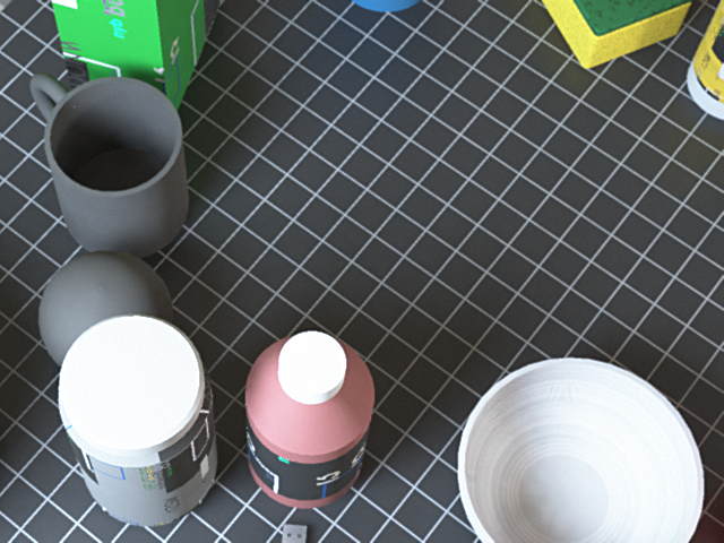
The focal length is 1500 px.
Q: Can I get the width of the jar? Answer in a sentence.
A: Edge to edge, the jar spans 2.7 inches.
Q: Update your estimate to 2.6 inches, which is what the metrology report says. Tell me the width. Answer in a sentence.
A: The jar has a width of 2.6 inches.
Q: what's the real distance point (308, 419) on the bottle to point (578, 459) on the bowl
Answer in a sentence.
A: A straight line from point (308, 419) on the bottle to point (578, 459) on the bowl would be 6.8 inches long.
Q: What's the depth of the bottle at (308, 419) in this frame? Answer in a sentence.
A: The range from the camera to the bottle at (308, 419) is 26.3 inches.
